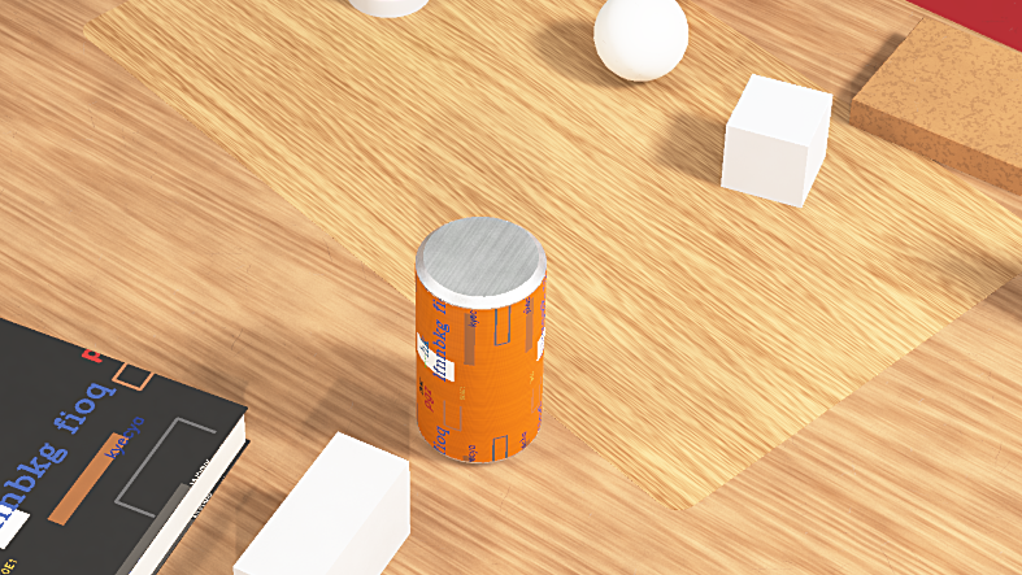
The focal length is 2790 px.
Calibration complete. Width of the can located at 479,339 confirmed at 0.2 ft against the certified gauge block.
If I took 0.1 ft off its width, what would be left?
0.1 ft
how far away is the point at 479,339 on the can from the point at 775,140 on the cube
about 0.8 ft
